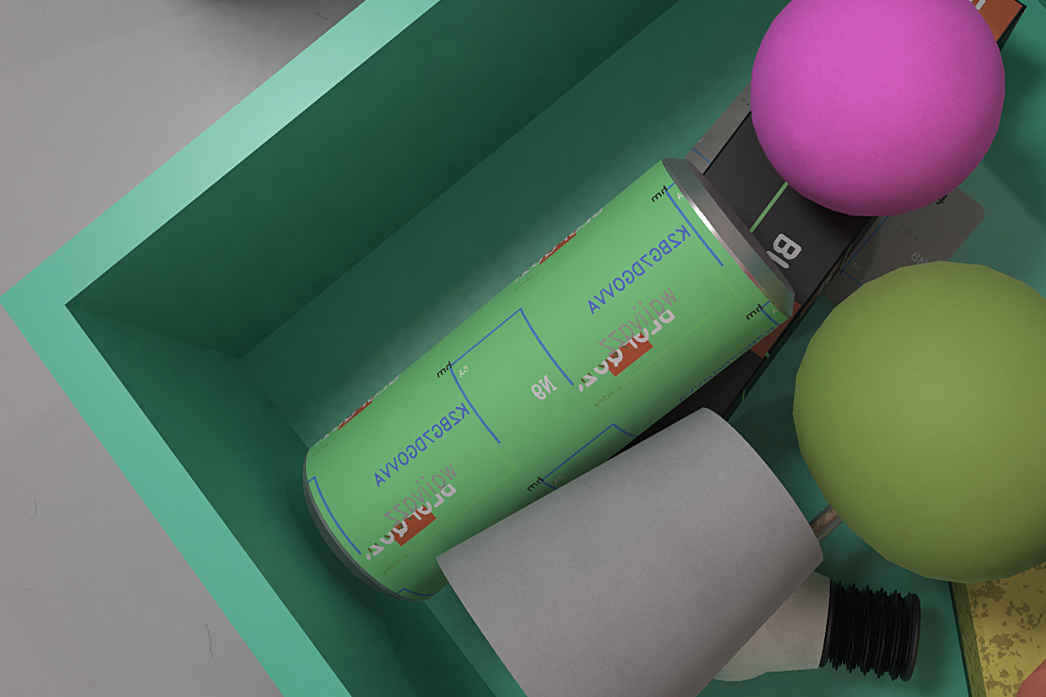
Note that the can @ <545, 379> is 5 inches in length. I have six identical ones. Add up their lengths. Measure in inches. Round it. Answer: 30 inches
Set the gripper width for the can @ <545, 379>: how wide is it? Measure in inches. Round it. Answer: 2 inches
